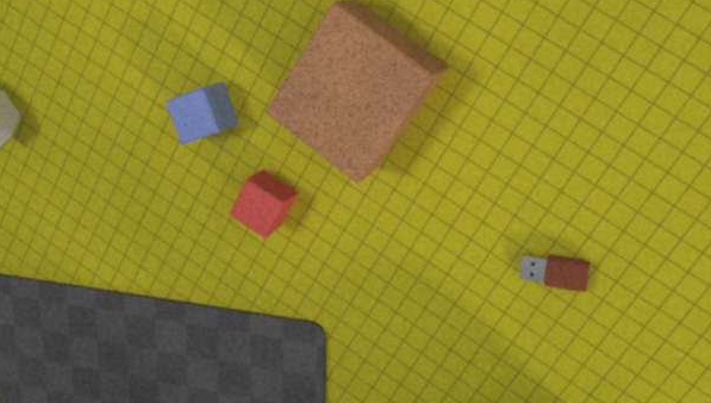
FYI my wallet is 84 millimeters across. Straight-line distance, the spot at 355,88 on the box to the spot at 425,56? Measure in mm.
37 millimeters
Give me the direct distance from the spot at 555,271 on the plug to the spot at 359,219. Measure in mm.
101 millimeters
